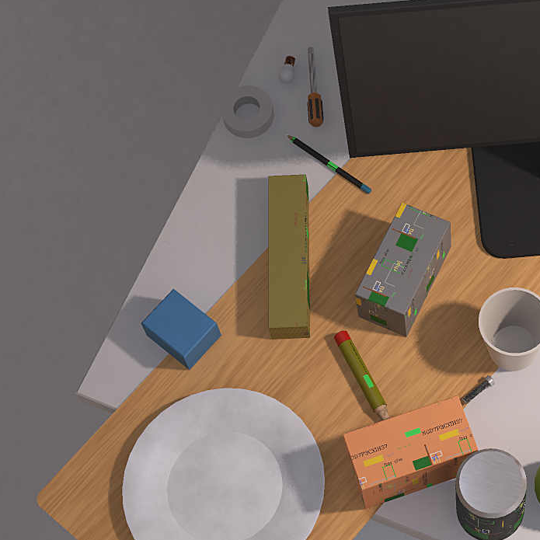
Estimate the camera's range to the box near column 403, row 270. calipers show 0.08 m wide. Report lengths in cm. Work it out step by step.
Real size ≈ 8.0 cm, as given
Endpoints: (375, 255), (433, 283)
Size in the image = sqrt((433 - 375)^2 + (283 - 255)^2) = 64 px
Focal length ≈ 1750 px
Depth = focal length * real size / size in the image = 1750 * 8.0 / 64 = 218.8 cm
